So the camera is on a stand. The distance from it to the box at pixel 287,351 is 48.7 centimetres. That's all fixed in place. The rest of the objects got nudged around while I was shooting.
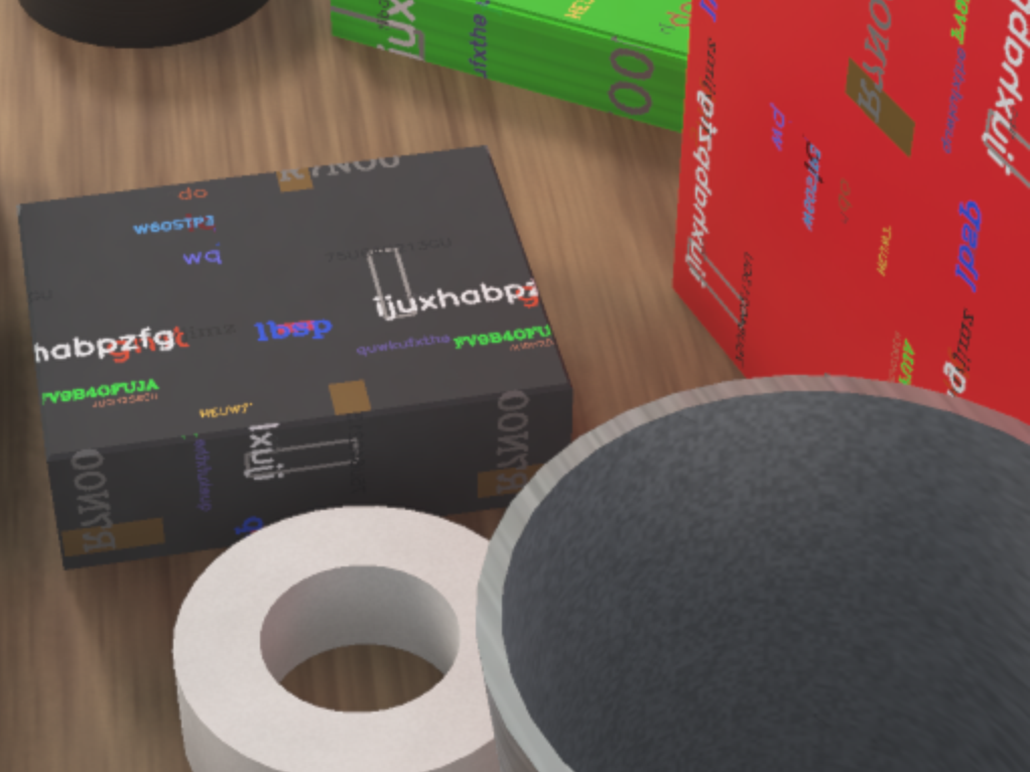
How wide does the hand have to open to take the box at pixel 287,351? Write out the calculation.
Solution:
Depth = 48.7 cm (given)
Endpoints: (40, 387), (546, 315)
Size in the image = √((546 − 40)² + (387 − 315)²) = 511 px
Focal length ≈ 2540 px
True size = depth × size in the image / focal length = 48.7 × 511 / 2540 = 9.8 cm
